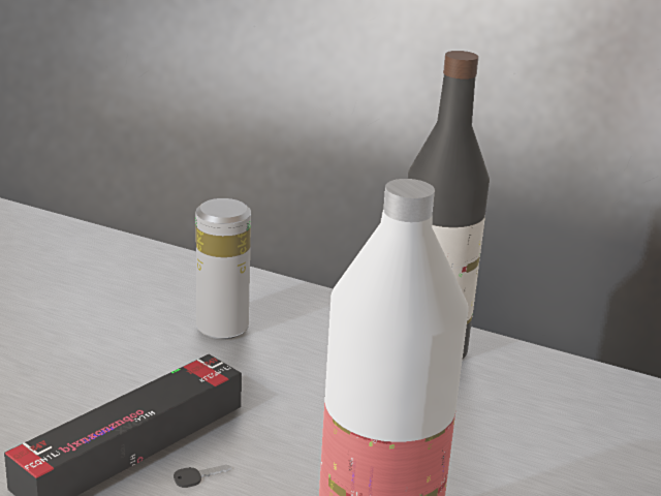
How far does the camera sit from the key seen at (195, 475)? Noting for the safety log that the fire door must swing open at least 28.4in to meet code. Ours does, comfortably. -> ~34.9in
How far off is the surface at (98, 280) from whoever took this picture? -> ~46.5in
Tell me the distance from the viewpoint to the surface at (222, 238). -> ~40.6in
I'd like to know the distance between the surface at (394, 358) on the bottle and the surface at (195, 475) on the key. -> ~11.6in
